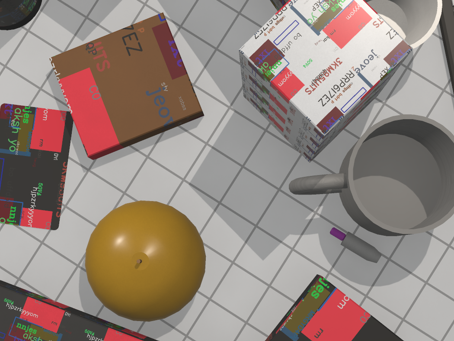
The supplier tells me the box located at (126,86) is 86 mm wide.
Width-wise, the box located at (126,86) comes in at 86 mm.
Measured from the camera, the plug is 828 mm away.
